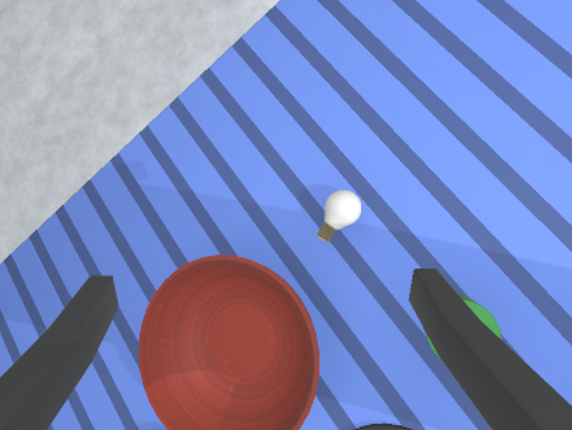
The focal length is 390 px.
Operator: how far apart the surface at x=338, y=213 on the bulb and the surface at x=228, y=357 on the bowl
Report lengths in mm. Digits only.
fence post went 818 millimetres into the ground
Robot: 143
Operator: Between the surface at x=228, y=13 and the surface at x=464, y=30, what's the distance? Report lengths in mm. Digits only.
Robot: 993
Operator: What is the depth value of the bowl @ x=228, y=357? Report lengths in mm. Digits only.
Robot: 306
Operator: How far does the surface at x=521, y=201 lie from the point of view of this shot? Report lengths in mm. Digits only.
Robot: 266
